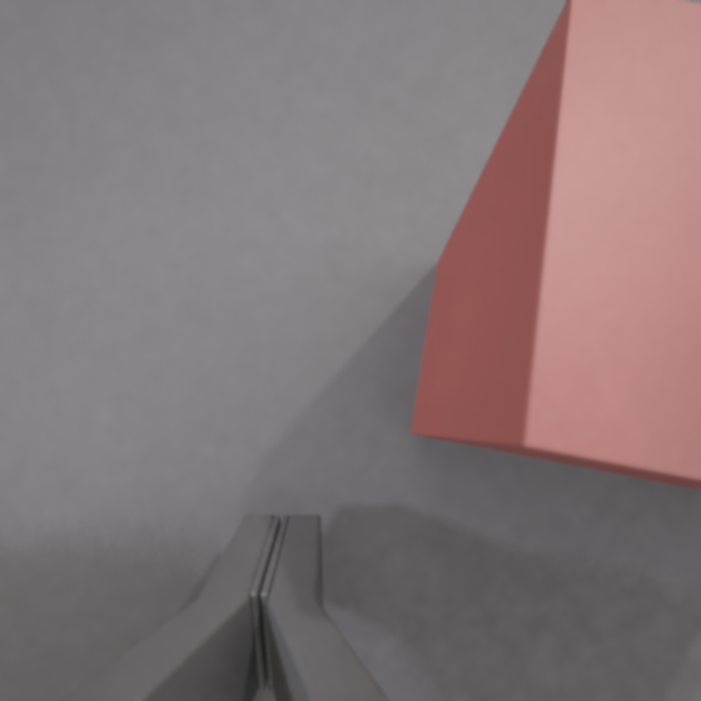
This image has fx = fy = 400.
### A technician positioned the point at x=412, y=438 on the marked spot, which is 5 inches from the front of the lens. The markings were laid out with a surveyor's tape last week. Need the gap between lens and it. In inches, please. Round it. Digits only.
5

